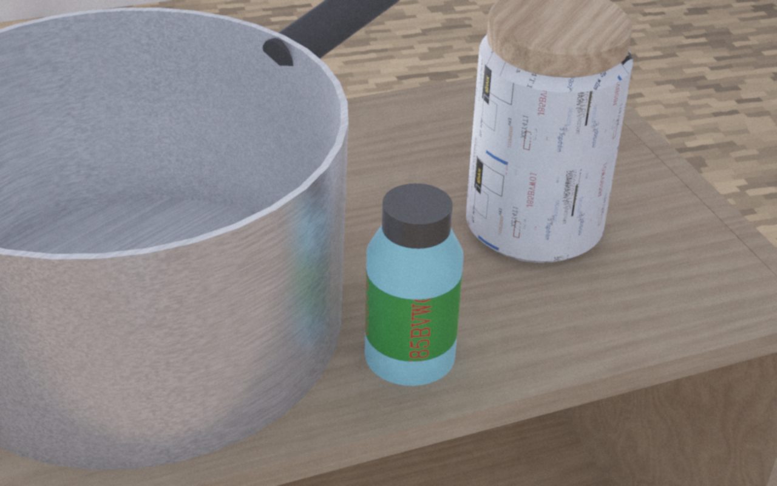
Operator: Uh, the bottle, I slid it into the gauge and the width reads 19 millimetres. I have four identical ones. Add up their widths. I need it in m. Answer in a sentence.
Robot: Going by the figure you gave, it's 0.076 m.
